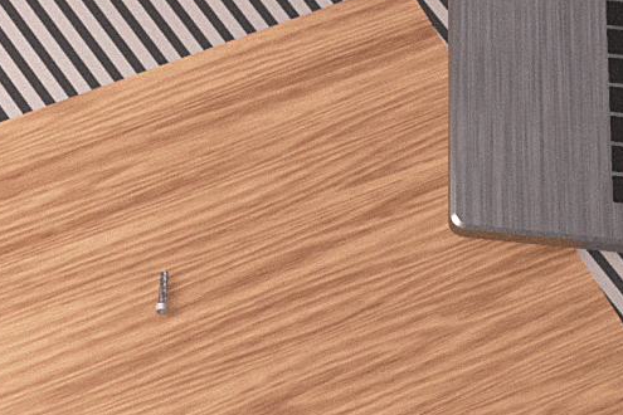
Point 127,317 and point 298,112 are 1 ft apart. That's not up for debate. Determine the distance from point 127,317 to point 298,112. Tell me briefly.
The 3D distance between point 127,317 and point 298,112 comes to 1 ft.

